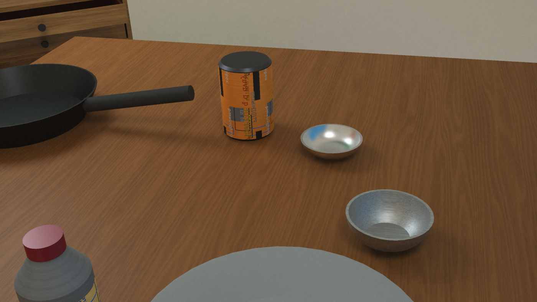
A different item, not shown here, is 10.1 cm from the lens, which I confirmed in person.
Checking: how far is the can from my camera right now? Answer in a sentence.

The depth is 79.5 cm.

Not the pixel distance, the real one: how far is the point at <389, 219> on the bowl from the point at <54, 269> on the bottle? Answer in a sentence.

My estimate is 36.1 cm.

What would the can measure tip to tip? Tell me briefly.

Probably 12.5 cm.

